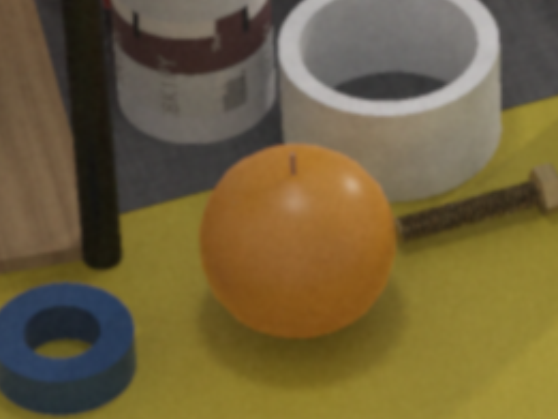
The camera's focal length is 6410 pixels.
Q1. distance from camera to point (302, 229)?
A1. 2.59 m

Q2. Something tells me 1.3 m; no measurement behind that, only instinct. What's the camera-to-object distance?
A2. 2.59 m

